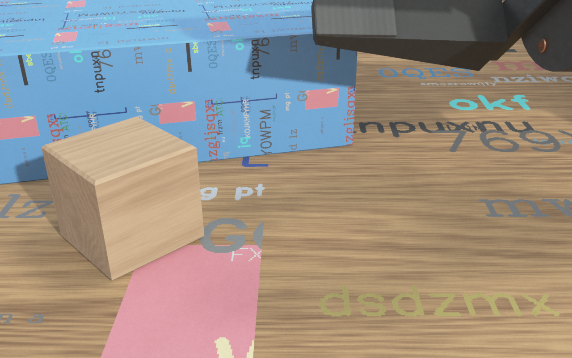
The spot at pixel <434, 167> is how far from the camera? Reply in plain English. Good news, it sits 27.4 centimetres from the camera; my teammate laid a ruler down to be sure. Depth: 27.4 centimetres.
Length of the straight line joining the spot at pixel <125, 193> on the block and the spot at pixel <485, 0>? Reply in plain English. I get 14.8 centimetres.
